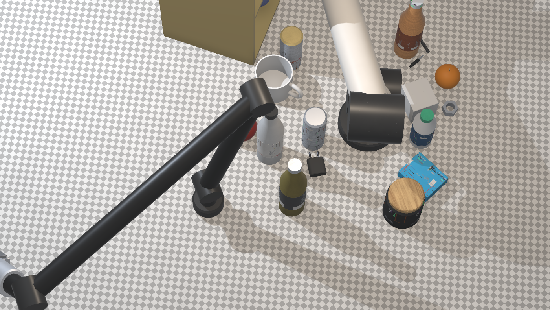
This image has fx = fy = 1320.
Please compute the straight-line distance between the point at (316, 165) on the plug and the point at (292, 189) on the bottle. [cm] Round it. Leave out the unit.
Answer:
18
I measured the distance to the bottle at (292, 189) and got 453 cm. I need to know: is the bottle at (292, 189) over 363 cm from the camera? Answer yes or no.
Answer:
Yes.
